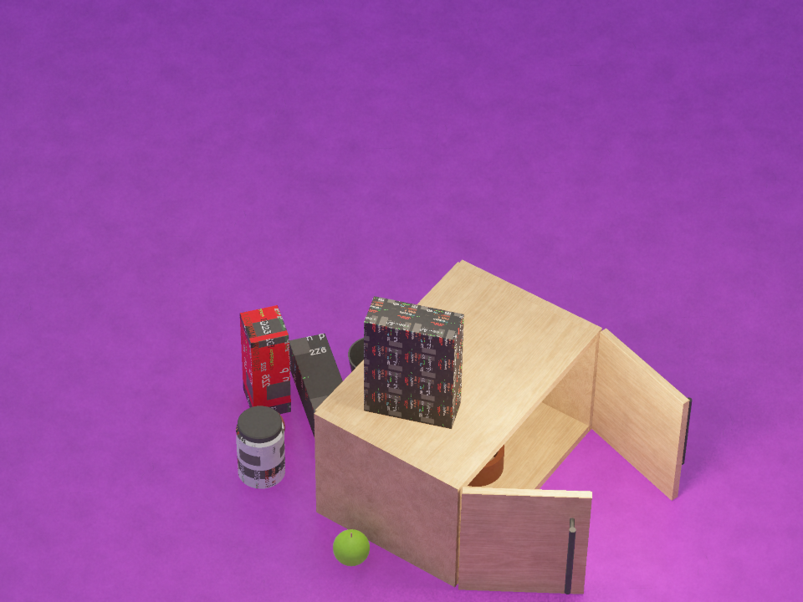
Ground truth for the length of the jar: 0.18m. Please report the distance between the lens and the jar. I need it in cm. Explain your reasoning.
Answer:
Physical size ≈ 18.0 cm (given)
Endpoints: (259, 406), (262, 488)
Size in pixels = √((262 − 259)² + (488 − 406)²) = 82 px
Focal length ≈ 2800 px
Distance from the camera = focal length × physical size ÷ size in pixels = 2800 × 18.0 ÷ 82 = 614.6 cm
